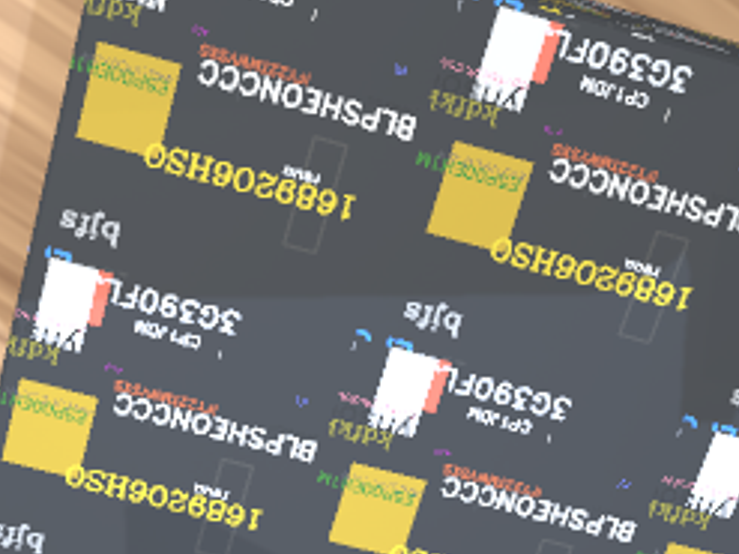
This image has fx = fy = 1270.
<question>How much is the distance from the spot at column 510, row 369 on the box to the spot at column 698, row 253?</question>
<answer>3.2 cm</answer>
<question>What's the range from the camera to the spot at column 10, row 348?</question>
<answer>18.2 cm</answer>
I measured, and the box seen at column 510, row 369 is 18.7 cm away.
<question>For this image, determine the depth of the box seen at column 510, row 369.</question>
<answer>18.7 cm</answer>
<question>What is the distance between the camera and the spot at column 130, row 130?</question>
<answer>17.4 cm</answer>
